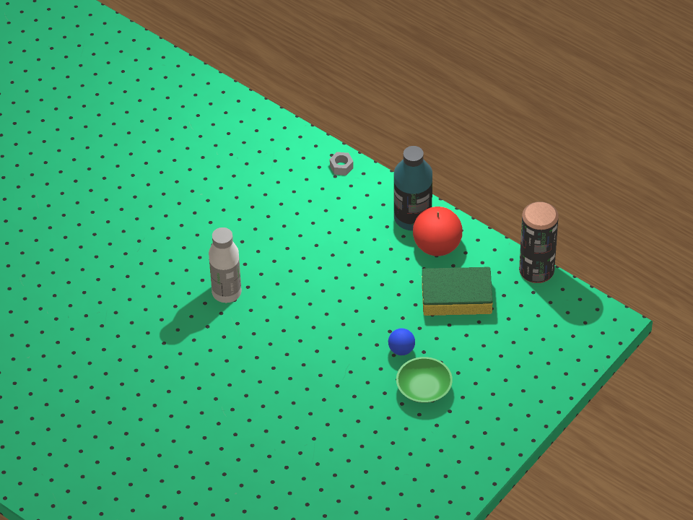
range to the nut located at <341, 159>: 4.15 metres
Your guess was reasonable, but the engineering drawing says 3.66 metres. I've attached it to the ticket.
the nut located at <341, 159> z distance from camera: 3.66 metres
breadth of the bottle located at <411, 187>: 0.05 metres
